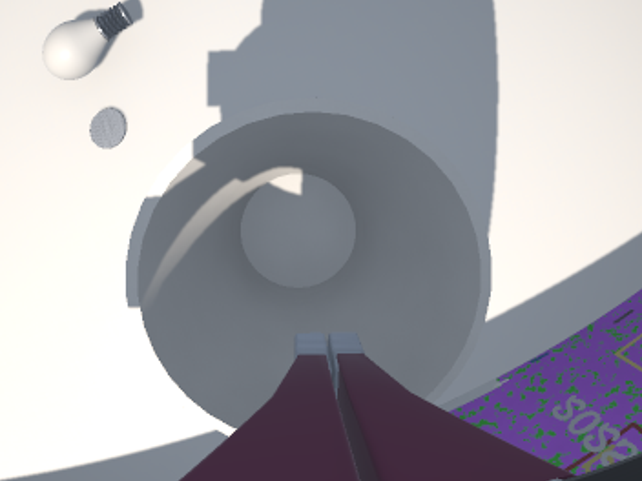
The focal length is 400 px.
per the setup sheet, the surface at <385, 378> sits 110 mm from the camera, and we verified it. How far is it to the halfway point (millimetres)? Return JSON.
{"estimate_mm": 55}
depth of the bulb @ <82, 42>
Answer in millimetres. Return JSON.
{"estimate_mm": 194}
